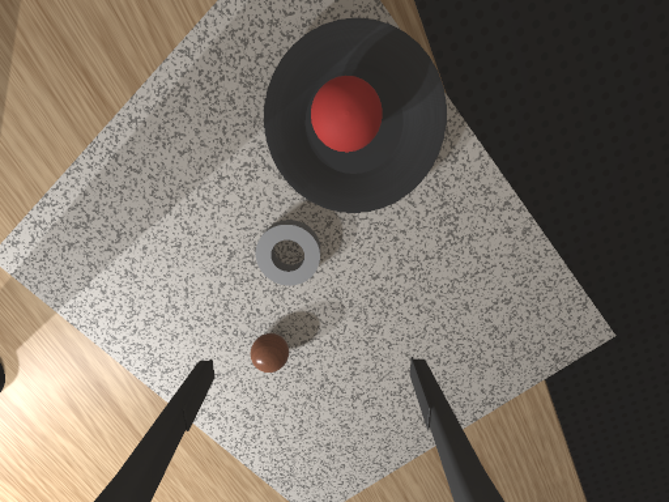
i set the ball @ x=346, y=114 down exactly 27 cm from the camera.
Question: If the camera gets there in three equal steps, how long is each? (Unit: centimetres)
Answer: 9

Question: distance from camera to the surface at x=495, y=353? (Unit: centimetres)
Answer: 41.1

